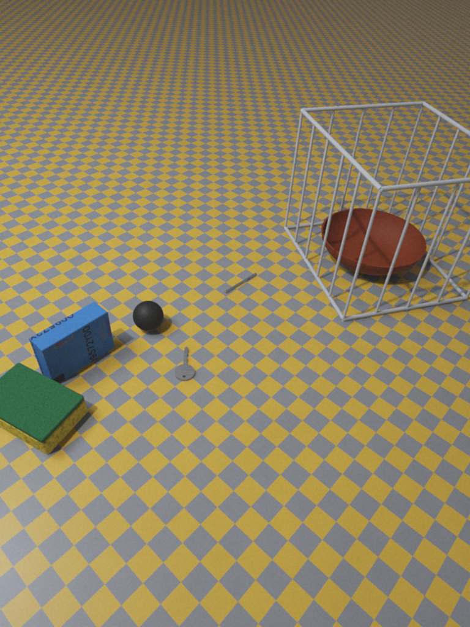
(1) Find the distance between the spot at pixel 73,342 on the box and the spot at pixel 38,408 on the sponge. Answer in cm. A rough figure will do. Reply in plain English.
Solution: Approximately 9 cm.
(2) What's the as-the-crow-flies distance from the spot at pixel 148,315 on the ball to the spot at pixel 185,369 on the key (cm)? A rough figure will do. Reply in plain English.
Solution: About 9 cm, straight-line.
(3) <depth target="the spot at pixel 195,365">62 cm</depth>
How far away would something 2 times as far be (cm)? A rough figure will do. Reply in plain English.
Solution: It works out to 124 cm.
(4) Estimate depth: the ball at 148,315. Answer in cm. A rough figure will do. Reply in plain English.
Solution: 63 cm from the camera.
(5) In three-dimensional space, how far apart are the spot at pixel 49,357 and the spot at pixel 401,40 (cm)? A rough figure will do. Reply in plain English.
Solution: Straight line: 205 cm.
